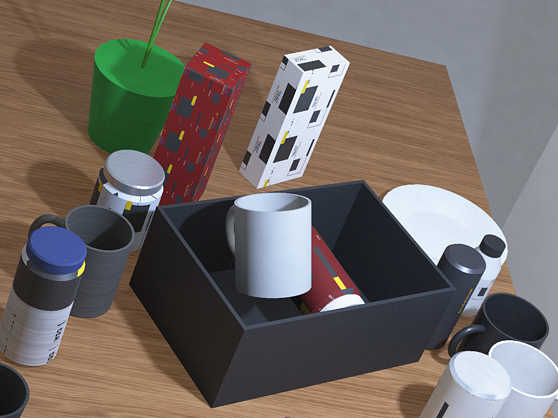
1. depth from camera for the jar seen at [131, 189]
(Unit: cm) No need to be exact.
About 171 cm.
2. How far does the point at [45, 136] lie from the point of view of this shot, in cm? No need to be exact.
Estimated at 191 cm.
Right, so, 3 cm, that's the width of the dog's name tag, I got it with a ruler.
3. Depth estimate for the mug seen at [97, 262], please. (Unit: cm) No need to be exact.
It's roughly 162 cm from the lens.
